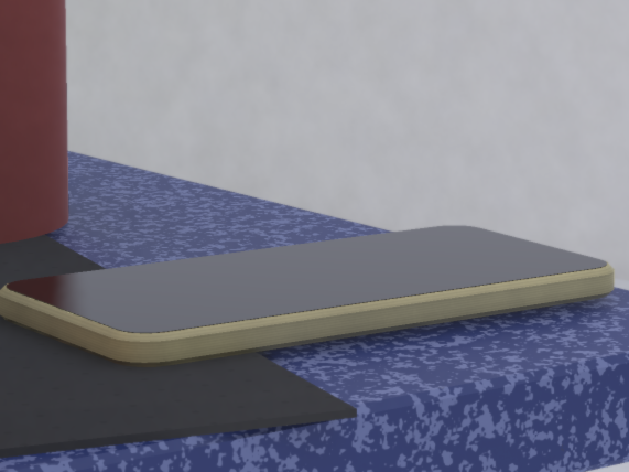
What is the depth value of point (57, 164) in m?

I'd say 0.807 m.

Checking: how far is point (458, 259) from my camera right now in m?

0.727 m, roughly.

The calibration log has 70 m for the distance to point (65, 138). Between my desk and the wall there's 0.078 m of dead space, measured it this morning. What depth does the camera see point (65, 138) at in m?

About 0.815 m, going by the photo. Is 70 m a typo?

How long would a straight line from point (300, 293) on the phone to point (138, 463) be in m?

Straight line: 0.113 m.

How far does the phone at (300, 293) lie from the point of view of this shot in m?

About 0.685 m.

